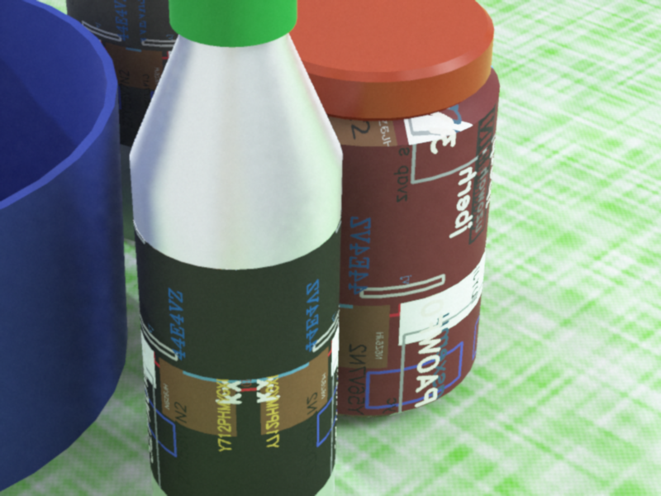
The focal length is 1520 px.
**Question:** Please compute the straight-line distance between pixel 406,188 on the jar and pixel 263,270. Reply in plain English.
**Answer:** The 3D distance between pixel 406,188 on the jar and pixel 263,270 comes to 6.7 centimeters.

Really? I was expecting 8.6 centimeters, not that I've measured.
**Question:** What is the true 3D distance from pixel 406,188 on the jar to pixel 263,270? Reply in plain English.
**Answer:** Going straight from pixel 406,188 on the jar to pixel 263,270 covers 6.7 centimeters.

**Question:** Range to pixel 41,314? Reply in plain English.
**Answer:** Pixel 41,314 is at a depth of 42.5 centimeters.

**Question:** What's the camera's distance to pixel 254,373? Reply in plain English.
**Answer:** The camera sees pixel 254,373 at a depth of 38.7 centimeters.

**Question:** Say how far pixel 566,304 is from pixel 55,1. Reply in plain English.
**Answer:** The distance from pixel 566,304 to pixel 55,1 is 31.6 centimeters.

